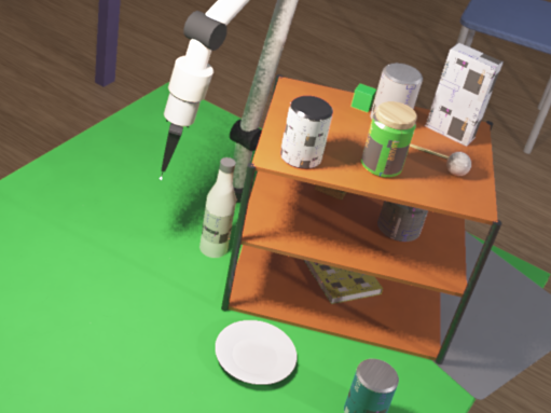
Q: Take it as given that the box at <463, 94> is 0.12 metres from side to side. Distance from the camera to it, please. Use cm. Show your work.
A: Real span = 12.0 cm (from the question)
Opposite edges: (439, 86), (487, 103)
Span in pixels = √((487 - 439)² + (103 - 86)²) = 51 px
Focal length ≈ 870 px
Distance from the camera = focal length × real span / span in pixels = 870 × 12.0 / 51 = 204.7 cm
